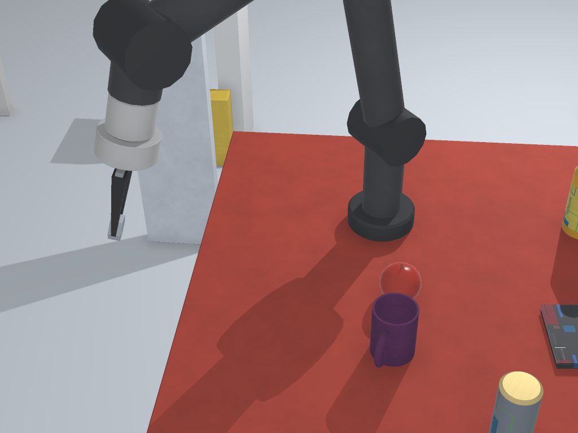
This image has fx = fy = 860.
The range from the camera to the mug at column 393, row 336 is 1.209 m.
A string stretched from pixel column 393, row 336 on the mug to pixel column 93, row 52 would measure 2.435 m.
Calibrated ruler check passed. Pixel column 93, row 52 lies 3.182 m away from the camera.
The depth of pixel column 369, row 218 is 1.396 m.
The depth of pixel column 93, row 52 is 3.182 m.
